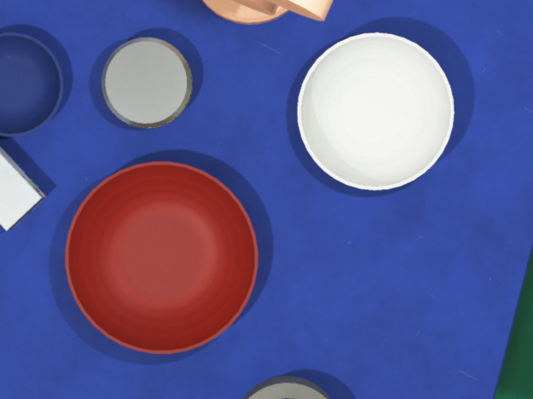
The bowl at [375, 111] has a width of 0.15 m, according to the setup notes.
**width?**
0.15 m.

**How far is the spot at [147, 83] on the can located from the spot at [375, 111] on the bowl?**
Approximately 0.23 m.

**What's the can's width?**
Approximately 0.09 m.

